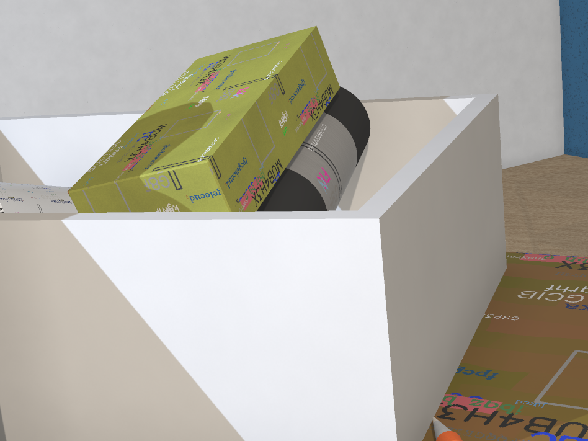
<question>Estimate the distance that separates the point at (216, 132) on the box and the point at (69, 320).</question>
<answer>0.123 m</answer>
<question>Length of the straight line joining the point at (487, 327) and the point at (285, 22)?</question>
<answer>2.803 m</answer>
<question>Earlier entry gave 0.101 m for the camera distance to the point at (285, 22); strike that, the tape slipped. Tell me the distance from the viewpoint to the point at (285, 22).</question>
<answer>3.348 m</answer>
